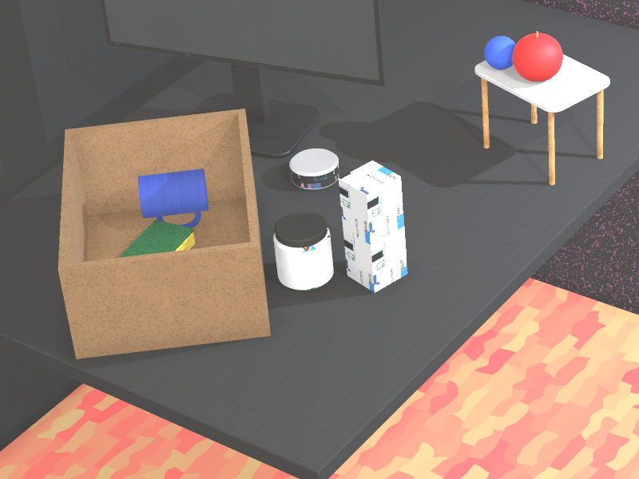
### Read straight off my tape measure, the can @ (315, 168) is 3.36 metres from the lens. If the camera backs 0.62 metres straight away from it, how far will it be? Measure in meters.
3.98 metres.

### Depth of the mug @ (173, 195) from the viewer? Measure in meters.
Around 3.22 metres.

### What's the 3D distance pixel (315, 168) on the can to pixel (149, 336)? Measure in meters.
Around 0.52 metres.

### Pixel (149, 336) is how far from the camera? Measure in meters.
Around 3.01 metres.

